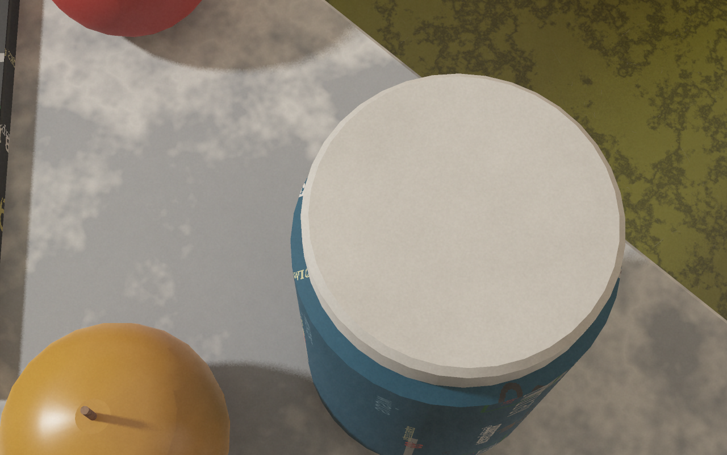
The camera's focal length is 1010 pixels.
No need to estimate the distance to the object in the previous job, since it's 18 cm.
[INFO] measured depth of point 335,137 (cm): 26.1
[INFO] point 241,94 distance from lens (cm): 42.1
